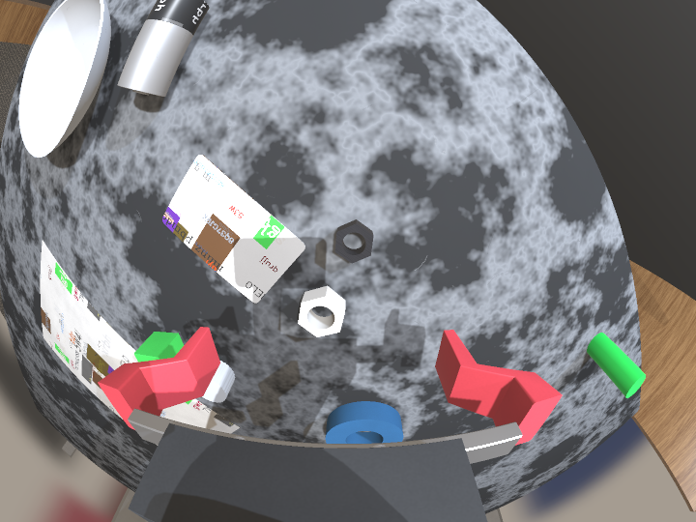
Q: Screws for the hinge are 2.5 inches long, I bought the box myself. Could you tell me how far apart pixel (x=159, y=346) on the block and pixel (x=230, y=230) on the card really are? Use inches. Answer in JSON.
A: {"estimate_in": 4.4}
